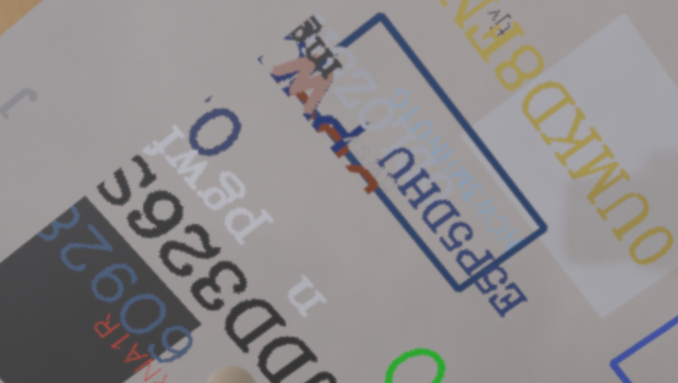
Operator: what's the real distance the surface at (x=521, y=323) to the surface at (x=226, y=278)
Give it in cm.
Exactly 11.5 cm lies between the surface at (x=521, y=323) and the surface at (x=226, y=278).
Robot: 11.5 cm
